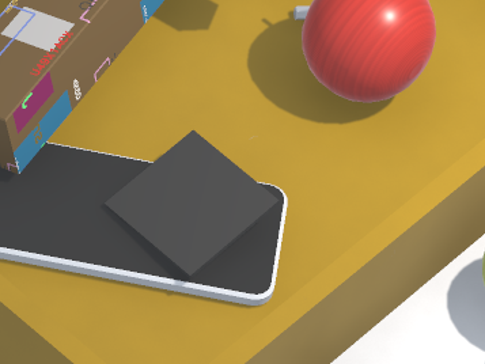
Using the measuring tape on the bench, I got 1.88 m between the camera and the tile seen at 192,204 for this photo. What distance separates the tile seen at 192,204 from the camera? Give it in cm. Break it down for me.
Depth = 188.0 cm (your figure)
There's nothing to calculate: the depth is 188.0 cm.
